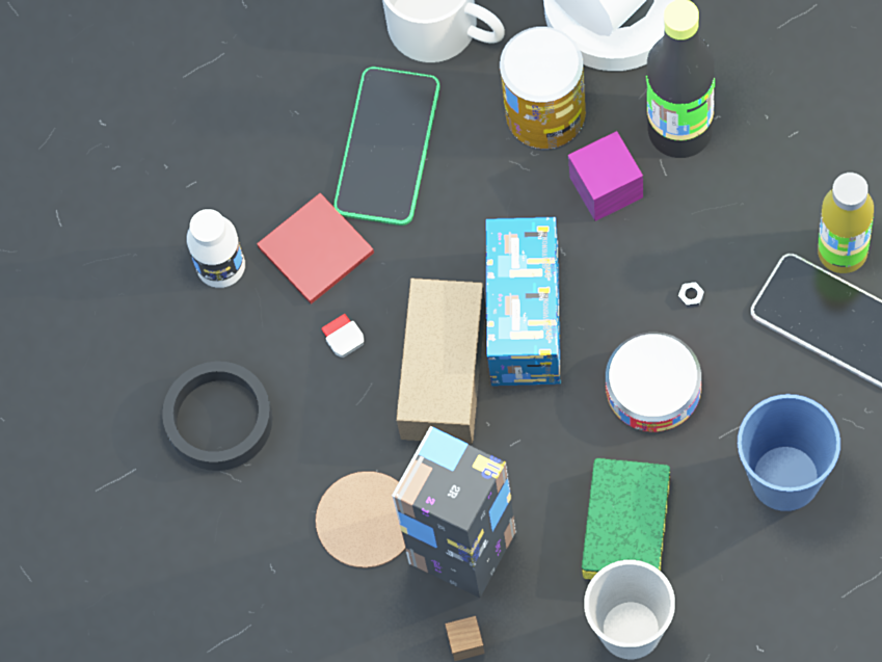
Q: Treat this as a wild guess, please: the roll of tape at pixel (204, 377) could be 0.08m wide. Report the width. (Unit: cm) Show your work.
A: Depth ≈ 293.1 cm
Edges: (169, 440), (265, 392)
Apparent size = √((265 − 169)² + (440 − 392)²) = 107 px
Focal length ≈ 3310 px
Actual size = depth × apparent size / focal length = 293.1 × 107 / 3310 = 9.5 cm
